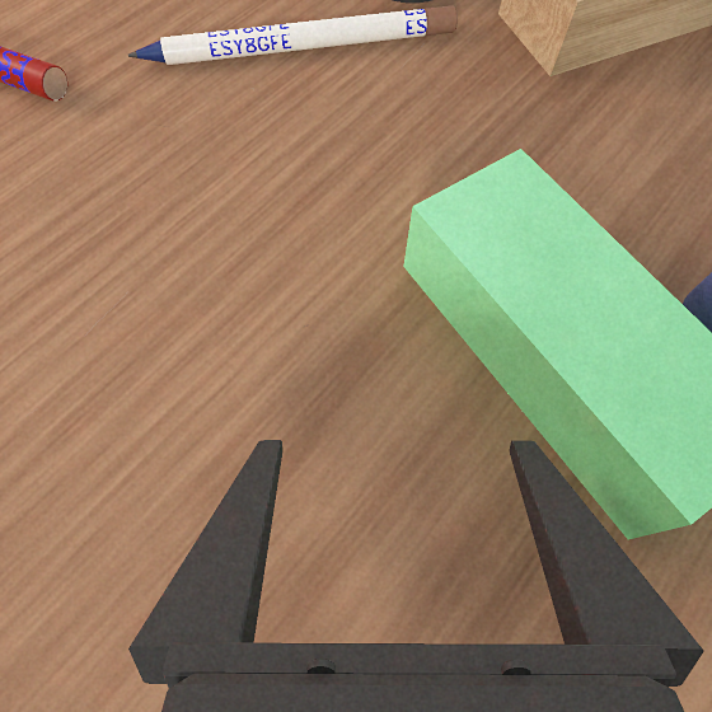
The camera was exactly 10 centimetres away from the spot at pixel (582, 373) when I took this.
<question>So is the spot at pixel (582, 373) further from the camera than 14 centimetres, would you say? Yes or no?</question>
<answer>No</answer>
